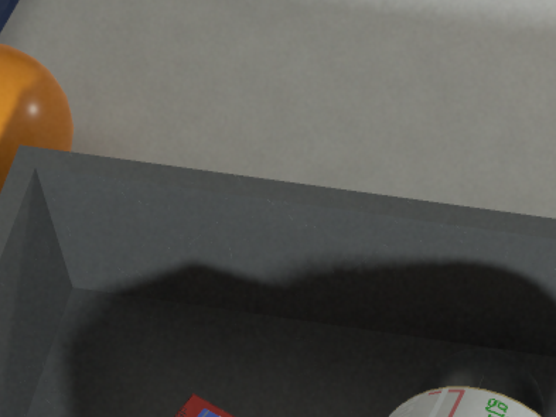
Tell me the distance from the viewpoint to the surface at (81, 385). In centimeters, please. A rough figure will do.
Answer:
80 cm
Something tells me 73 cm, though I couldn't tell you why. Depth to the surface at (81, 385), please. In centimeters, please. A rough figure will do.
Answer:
80 cm
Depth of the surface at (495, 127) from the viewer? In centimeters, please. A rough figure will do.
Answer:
85 cm
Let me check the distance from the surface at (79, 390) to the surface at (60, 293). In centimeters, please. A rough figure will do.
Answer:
4 cm
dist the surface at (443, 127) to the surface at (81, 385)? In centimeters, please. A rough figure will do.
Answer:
17 cm
